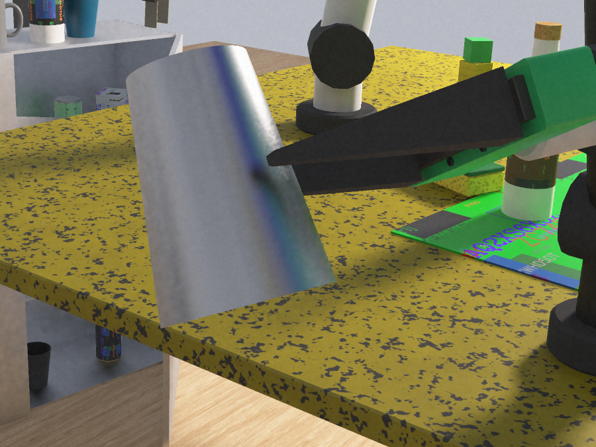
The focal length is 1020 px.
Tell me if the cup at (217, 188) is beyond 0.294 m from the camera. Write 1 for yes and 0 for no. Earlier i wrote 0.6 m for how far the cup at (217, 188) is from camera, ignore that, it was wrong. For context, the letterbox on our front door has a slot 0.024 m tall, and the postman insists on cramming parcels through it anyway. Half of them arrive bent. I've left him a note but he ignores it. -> 1
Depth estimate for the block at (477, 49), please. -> 1.626 m
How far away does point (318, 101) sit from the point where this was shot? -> 1.592 m
